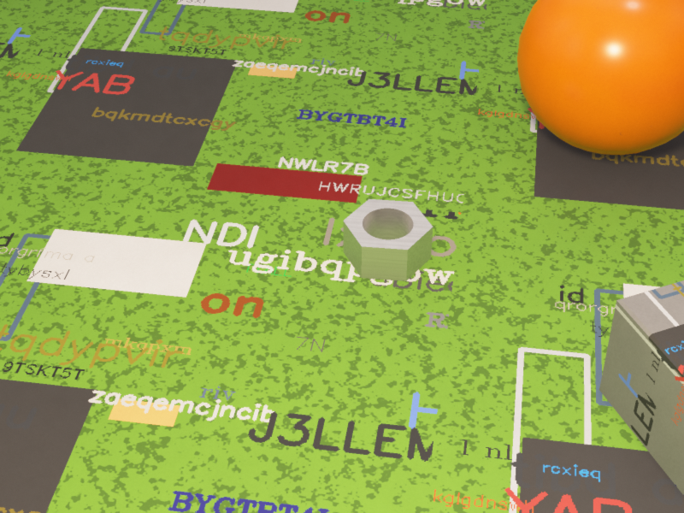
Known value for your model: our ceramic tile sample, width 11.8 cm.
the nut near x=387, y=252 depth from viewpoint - 38.8 cm
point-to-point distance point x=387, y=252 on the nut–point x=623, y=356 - 8.7 cm
